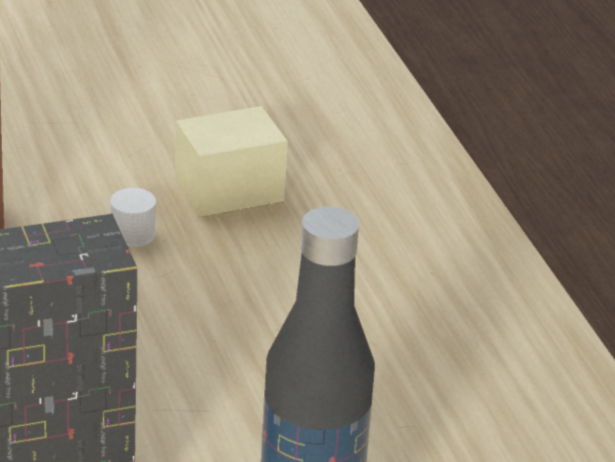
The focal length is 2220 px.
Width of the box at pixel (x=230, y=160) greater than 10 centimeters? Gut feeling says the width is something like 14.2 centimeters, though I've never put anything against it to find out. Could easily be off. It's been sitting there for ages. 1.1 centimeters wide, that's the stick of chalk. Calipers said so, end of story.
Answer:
no
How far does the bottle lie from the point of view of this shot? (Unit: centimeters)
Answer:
approx. 119.1 centimeters
